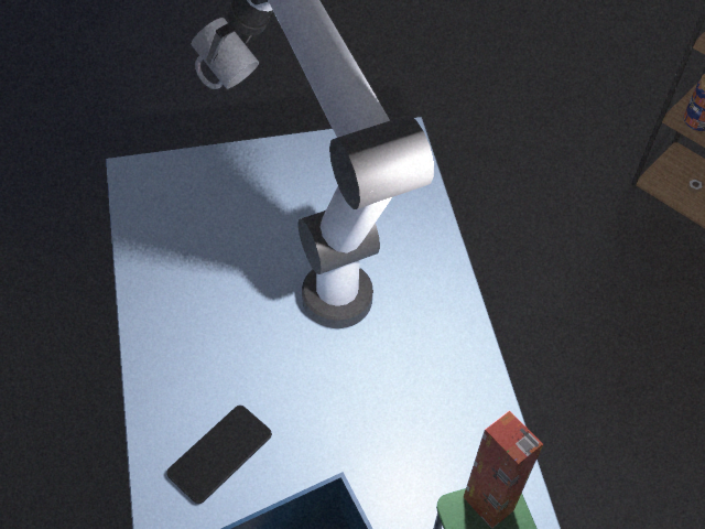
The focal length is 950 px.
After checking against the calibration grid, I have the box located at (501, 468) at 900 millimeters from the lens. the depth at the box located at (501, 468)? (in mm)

900 millimeters.

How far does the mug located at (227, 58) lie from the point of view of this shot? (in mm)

About 1588 millimeters.

